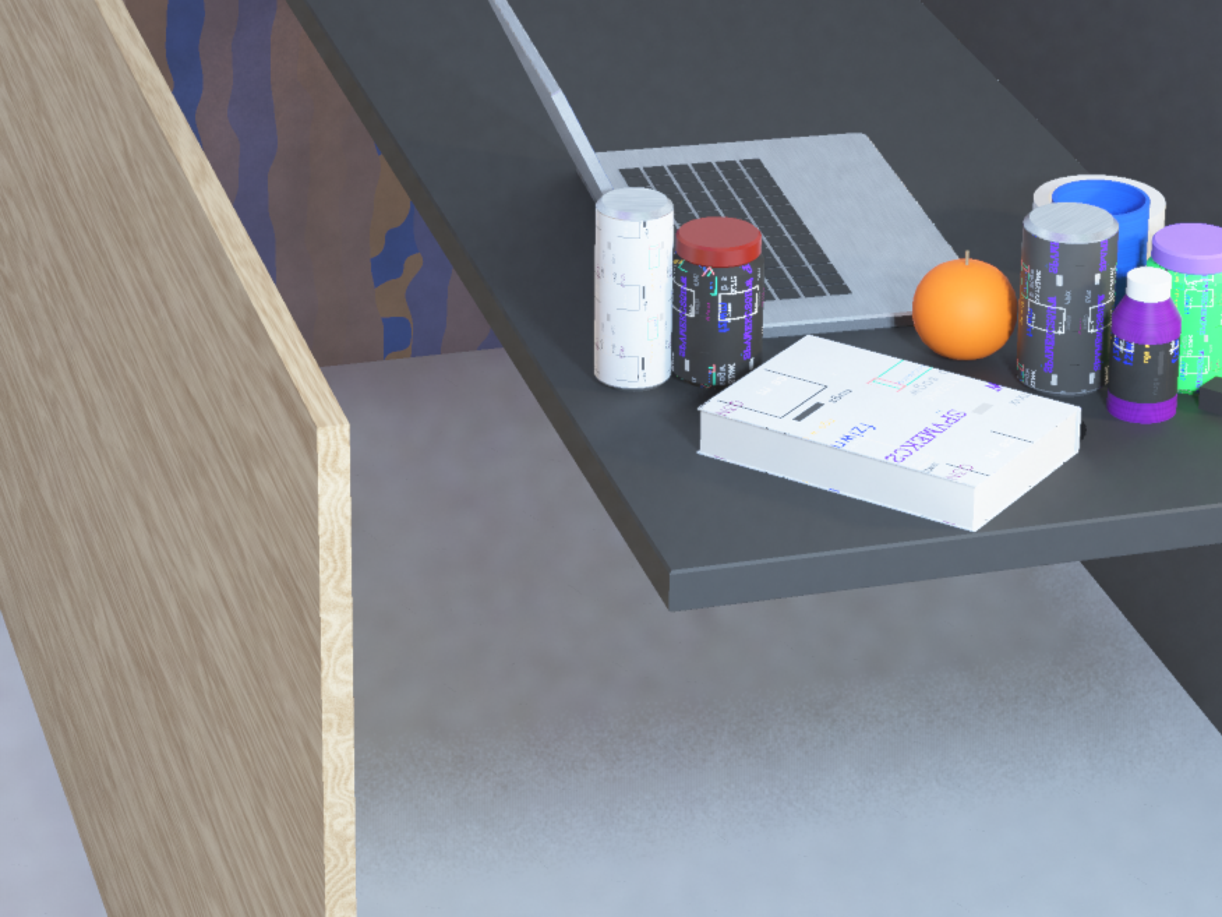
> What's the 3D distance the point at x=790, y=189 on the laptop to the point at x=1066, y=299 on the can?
Approximately 0.4 meters
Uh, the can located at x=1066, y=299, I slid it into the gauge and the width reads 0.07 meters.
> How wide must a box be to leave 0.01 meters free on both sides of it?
0.09 meters
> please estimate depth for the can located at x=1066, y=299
Approximately 3.47 meters
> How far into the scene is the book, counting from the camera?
Approximately 3.36 meters
